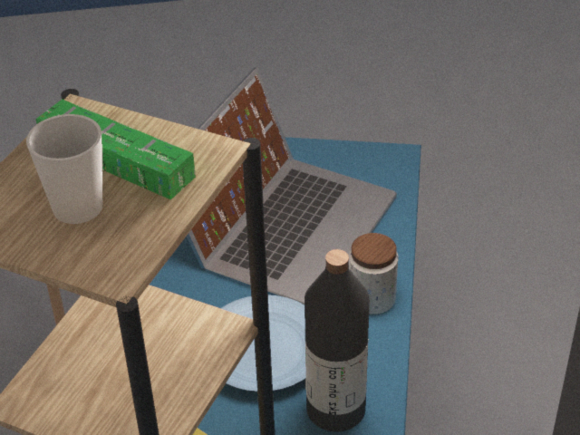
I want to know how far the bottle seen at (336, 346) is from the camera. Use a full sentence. The z-distance from the camera to the bottle seen at (336, 346) is 1543 mm.
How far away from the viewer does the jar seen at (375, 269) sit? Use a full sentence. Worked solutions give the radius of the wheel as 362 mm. The jar seen at (375, 269) is at a depth of 1771 mm.
